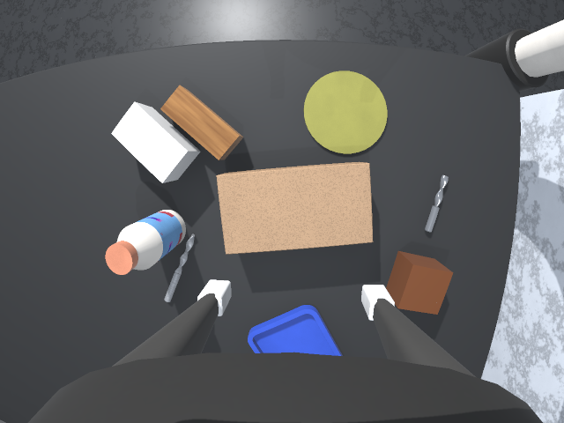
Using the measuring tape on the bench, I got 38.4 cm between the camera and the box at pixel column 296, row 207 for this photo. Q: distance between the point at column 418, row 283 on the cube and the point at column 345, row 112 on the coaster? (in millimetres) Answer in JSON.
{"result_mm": 245}
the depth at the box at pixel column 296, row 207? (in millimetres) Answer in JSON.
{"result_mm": 384}
